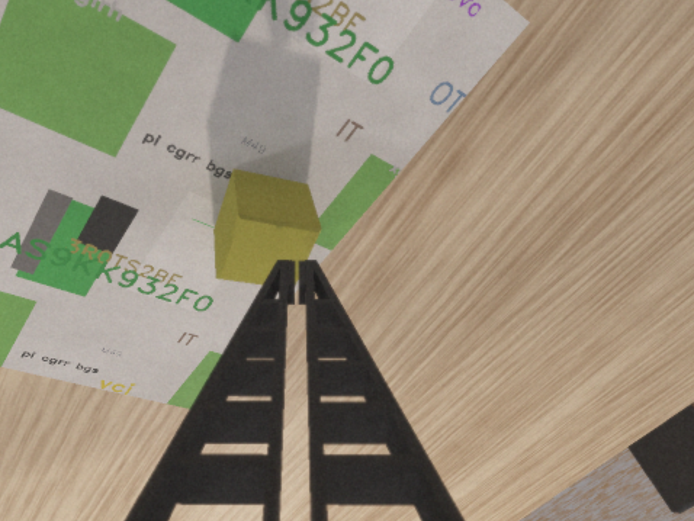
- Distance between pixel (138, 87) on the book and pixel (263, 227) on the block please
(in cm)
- Between pixel (138, 87) on the book and pixel (263, 227) on the block, the distance is 6 cm.
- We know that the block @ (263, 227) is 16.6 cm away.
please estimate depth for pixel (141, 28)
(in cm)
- The distance from the camera to pixel (141, 28) is 14.2 cm.
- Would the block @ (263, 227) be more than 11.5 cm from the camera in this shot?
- Yep.
